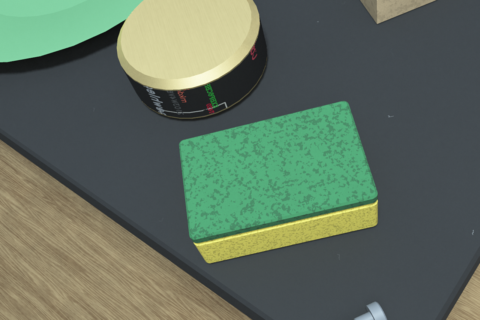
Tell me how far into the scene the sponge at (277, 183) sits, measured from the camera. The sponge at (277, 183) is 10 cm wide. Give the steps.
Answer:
Physical size = 10.0 cm (your figure)
Edges: (185, 202), (367, 161)
Size in the image = sqrt((367 - 185)^2 + (202 - 161)^2) = 187 px
Focal length: about 590 px
Depth = focal length * physical size / size in the image = 590 * 10.0 / 187 = 31.6 cm
